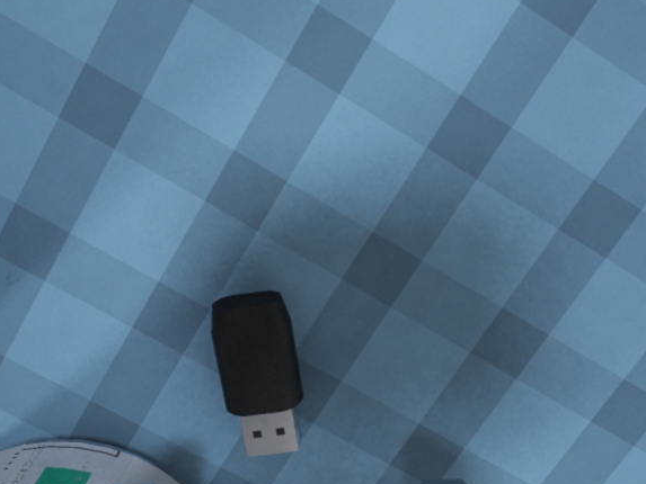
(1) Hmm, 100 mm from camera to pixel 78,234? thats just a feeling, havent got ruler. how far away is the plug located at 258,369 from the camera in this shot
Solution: 161 mm.
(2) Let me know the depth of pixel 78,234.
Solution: 164 mm.
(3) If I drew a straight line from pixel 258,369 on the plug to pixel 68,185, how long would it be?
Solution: 57 mm.
